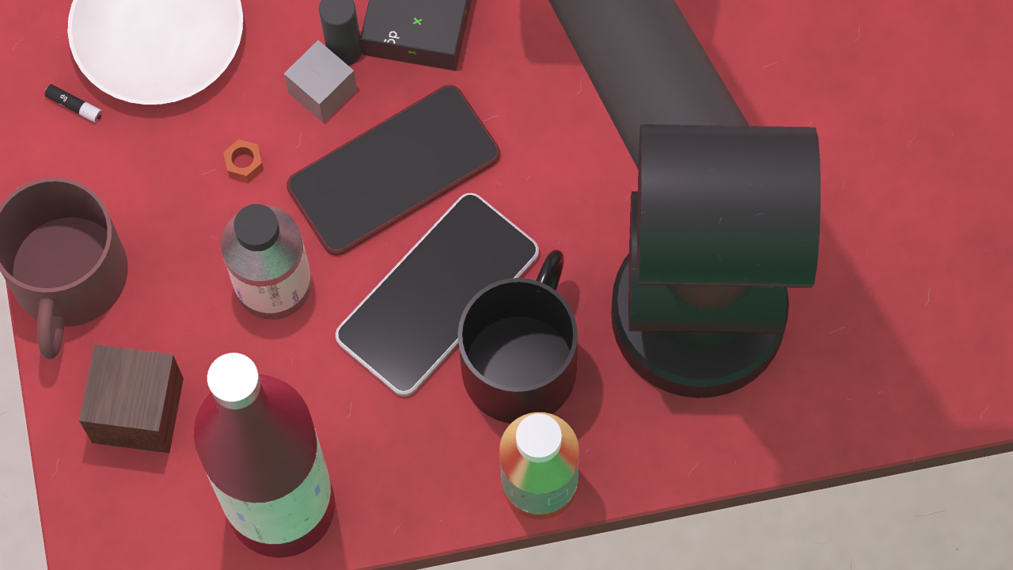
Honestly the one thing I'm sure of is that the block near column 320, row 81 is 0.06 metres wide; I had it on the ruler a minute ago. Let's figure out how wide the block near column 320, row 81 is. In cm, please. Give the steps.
Actual span = 6.0 cm (your figure)
No estimate is needed, so the answer is 6.0 cm.
